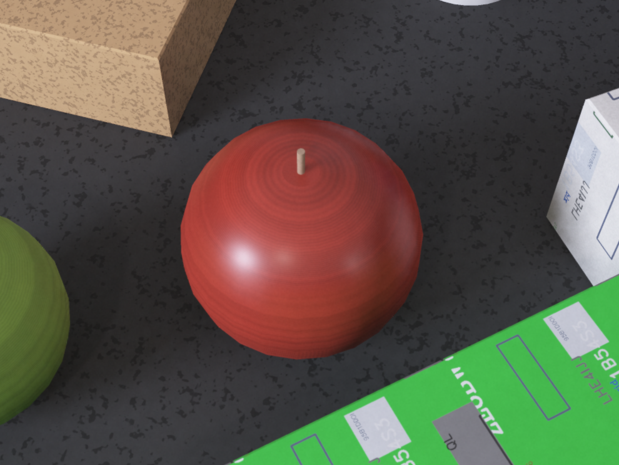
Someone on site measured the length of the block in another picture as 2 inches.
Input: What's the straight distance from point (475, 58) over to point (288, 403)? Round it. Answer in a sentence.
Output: My estimate is 7 inches.
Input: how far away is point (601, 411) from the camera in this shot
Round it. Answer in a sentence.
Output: Its depth is about 12 inches.
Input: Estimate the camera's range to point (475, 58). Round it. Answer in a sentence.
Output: It's 18 inches away.
